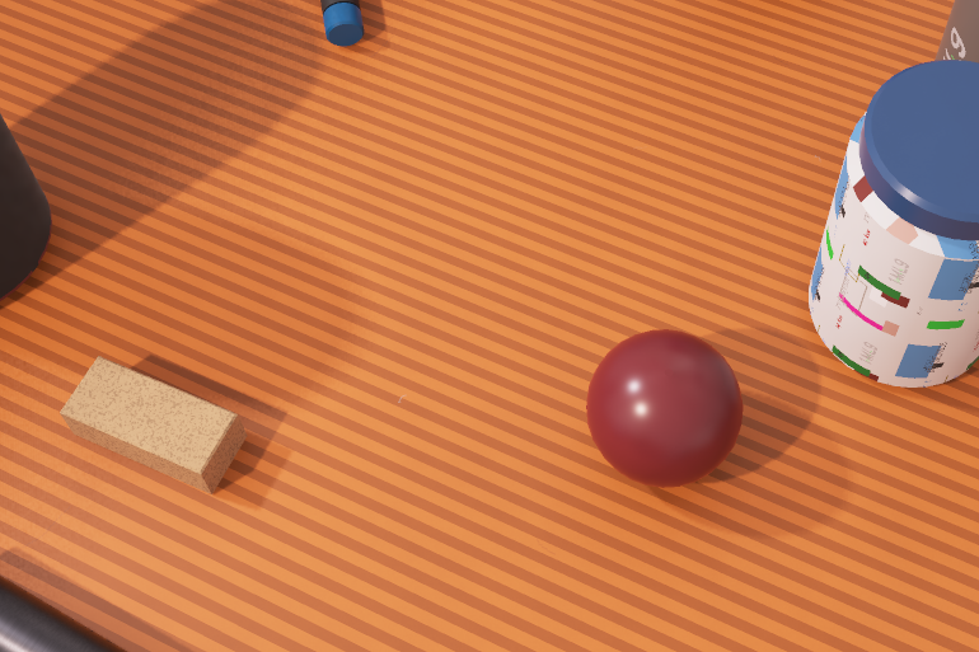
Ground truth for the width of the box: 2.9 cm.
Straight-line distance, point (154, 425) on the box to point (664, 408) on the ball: 18.8 cm.
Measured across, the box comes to 2.9 cm.
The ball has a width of 5.5 cm.
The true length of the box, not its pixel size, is 6.5 cm.
